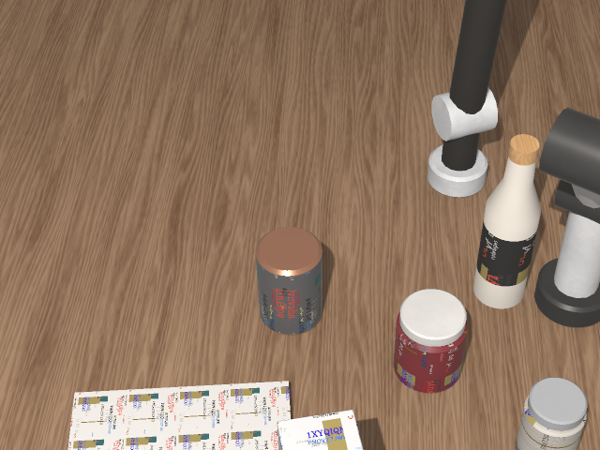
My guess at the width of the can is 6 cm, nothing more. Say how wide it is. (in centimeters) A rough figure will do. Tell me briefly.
Probably around 7 cm.
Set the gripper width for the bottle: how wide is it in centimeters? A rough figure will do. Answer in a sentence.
I'd put it at 6 cm.
